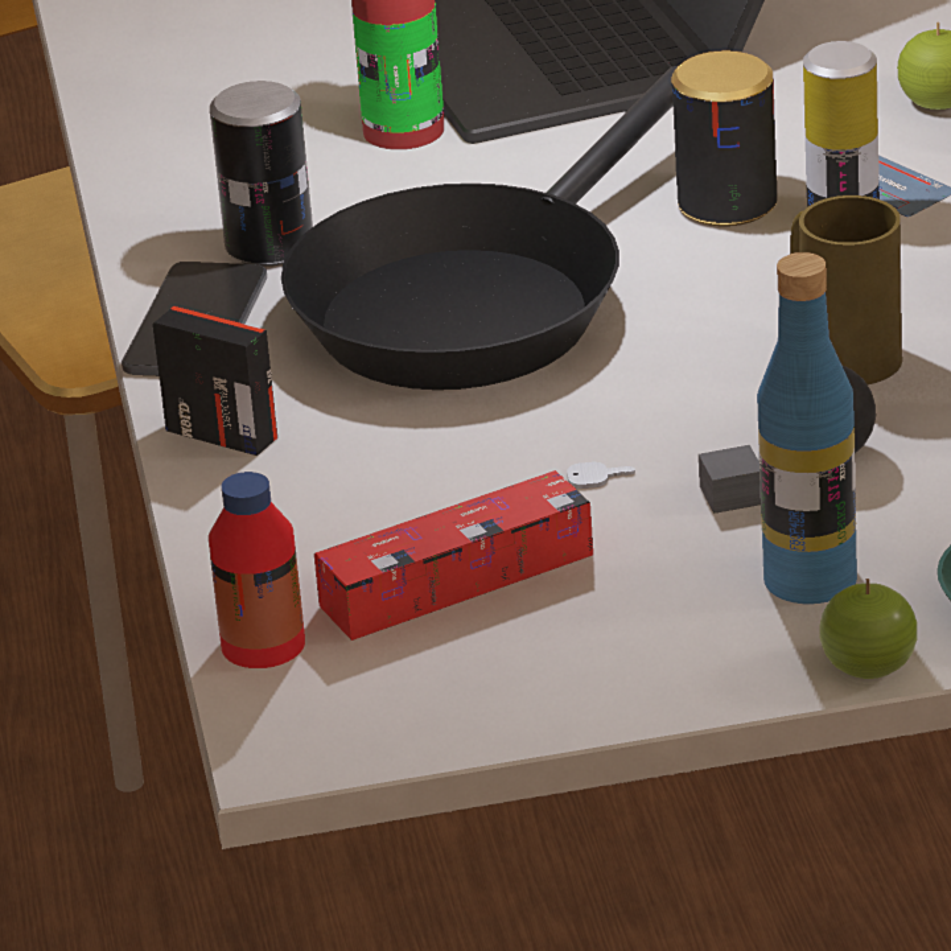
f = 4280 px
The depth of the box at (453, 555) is 2.7 m.
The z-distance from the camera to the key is 2.9 m.
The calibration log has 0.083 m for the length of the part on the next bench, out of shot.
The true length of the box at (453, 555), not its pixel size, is 0.2 m.
